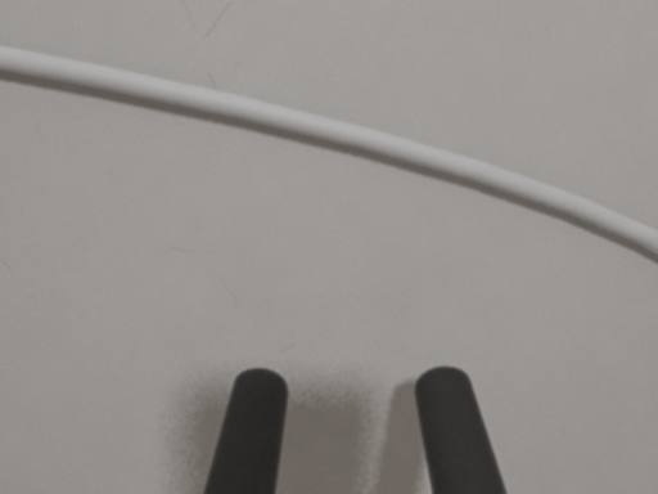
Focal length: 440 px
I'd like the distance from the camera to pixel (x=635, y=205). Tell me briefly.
Seen from the camera, pixel (x=635, y=205) lies at a depth of 12 cm.
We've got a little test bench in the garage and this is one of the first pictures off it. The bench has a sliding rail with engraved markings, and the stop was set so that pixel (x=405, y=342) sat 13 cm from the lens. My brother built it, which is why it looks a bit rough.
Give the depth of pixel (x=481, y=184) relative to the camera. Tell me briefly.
The camera sees pixel (x=481, y=184) at a depth of 11.6 cm.
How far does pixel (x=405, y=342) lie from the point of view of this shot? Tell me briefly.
The depth of pixel (x=405, y=342) is 13 cm.
